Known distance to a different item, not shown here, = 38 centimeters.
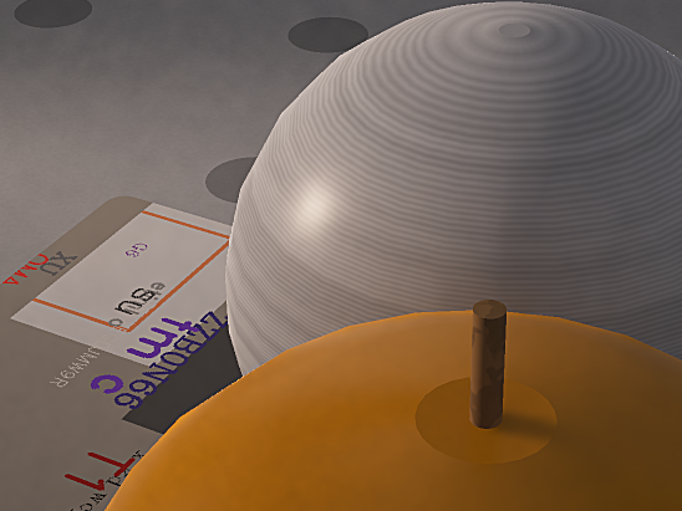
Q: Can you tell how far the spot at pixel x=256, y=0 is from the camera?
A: 36.8 centimeters
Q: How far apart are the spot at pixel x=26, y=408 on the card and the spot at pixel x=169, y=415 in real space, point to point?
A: 2 centimeters
